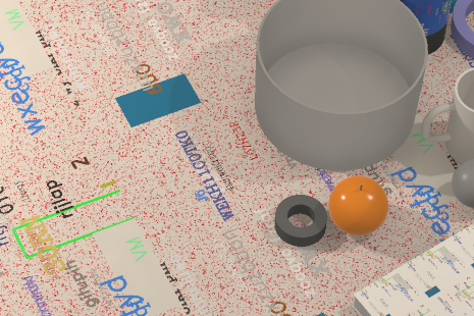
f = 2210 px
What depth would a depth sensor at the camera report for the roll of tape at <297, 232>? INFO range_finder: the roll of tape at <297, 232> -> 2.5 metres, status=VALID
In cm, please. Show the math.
Distance ≈ 250.0 cm (from the question)
There's nothing to calculate: the depth is 250.0 cm.
